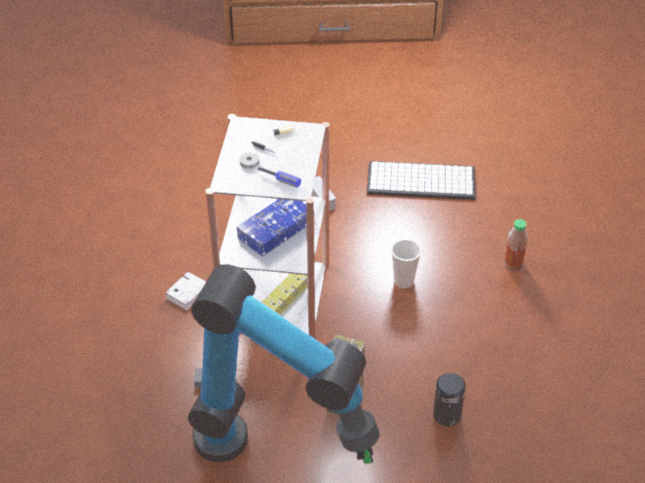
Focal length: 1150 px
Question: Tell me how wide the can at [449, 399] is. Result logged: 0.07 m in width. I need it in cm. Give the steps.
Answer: Actual size = 7.0 cm (your figure)
No estimate is needed, so the answer is 7.0 cm.
